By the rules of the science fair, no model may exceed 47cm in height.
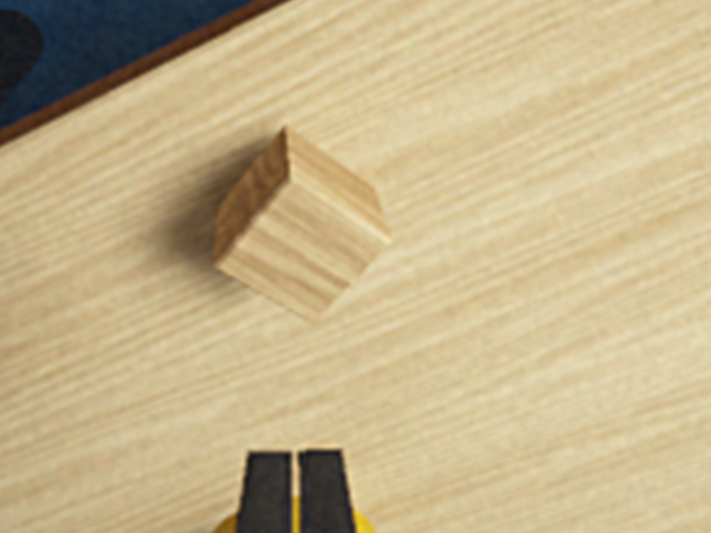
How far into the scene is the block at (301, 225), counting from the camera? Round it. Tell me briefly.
Approximately 22cm.
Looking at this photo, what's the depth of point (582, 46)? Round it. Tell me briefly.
24cm, roughly.
